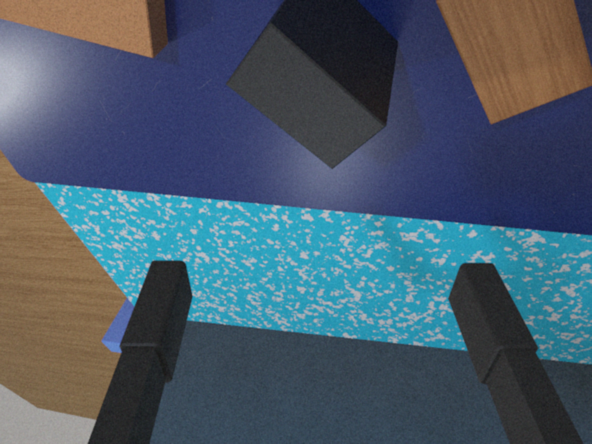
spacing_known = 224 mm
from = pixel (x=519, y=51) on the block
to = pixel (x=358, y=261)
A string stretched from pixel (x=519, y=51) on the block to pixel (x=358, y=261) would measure 224 mm.
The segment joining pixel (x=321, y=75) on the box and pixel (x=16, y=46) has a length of 249 mm.
